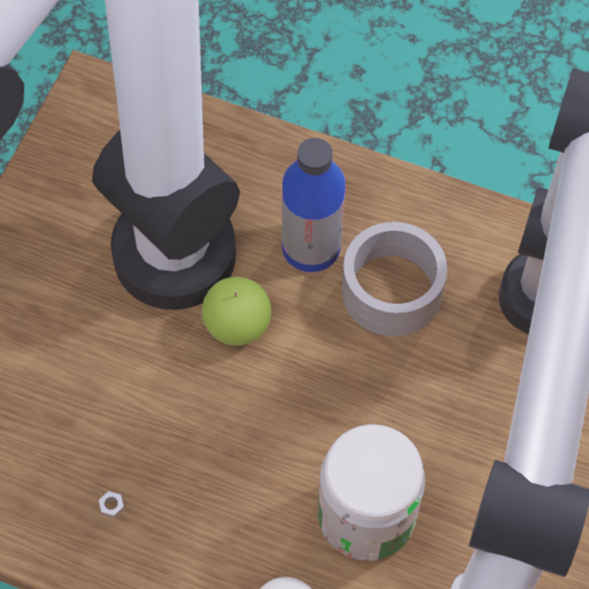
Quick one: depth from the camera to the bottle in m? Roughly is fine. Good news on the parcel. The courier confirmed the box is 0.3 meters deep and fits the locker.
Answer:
About 1.3 meters.
